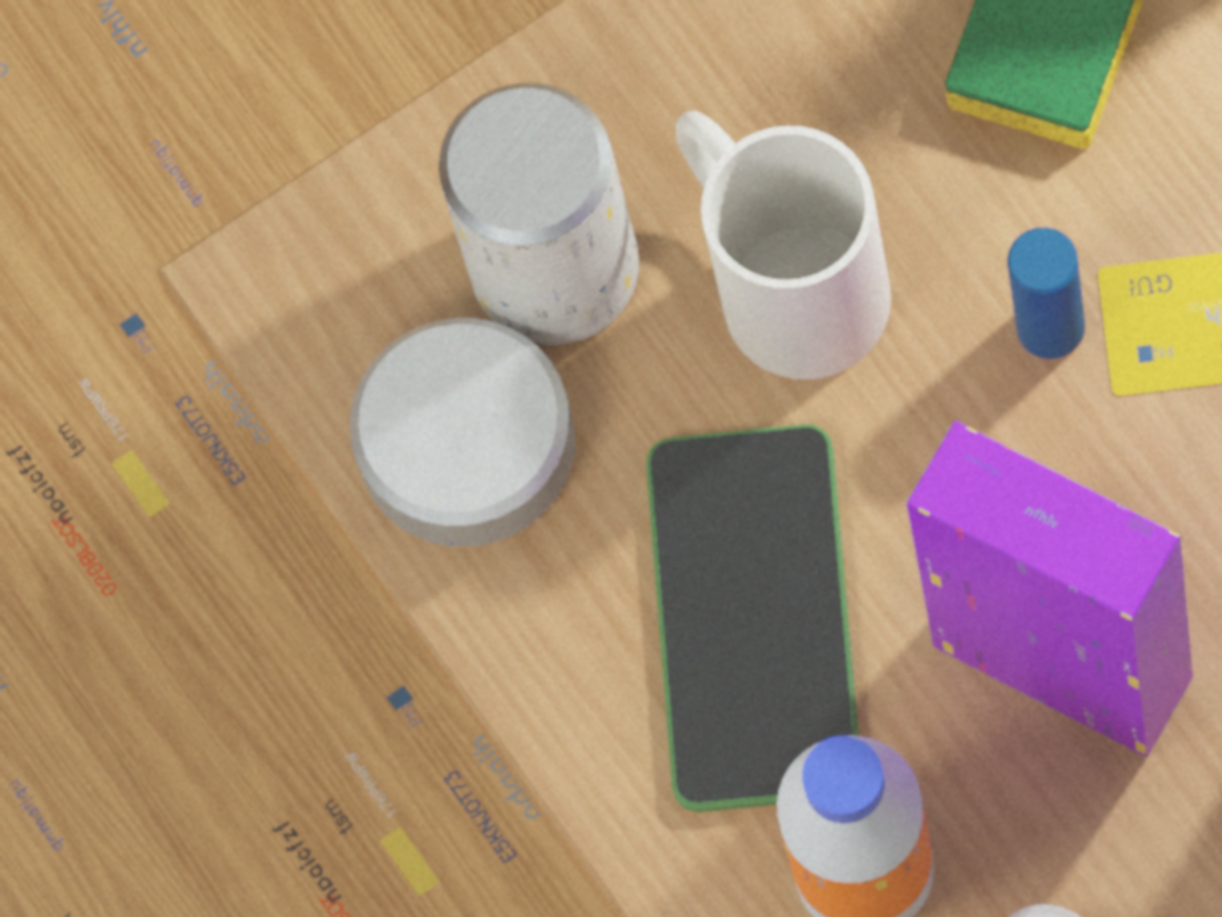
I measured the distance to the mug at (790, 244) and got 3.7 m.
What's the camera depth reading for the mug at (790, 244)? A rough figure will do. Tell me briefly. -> You said it's 3.7 m.
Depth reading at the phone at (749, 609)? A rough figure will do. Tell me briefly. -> It's 3.6 m away.
